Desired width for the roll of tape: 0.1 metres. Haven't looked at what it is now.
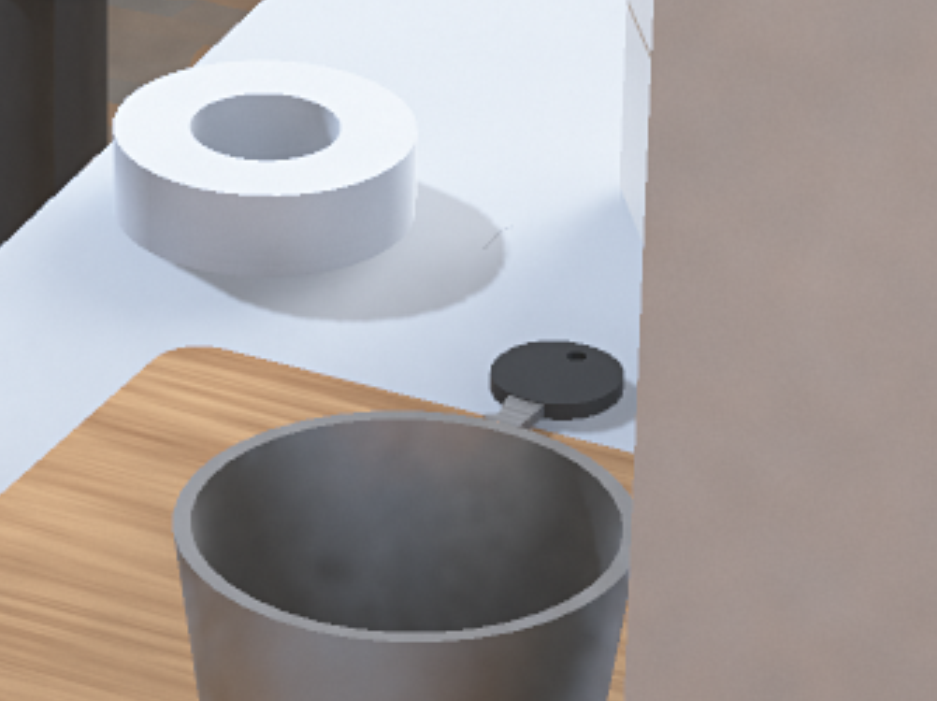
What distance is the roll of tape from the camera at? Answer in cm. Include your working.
True span ≈ 6.3 cm
Opposite edges: (113, 169), (413, 169)
Span in pixels = 413 - 113 = 300 px
Focal length ≈ 6930 px
Depth = focal length × true span / span in pixels = 6930 × 6.3 / 300 = 145.5 cm
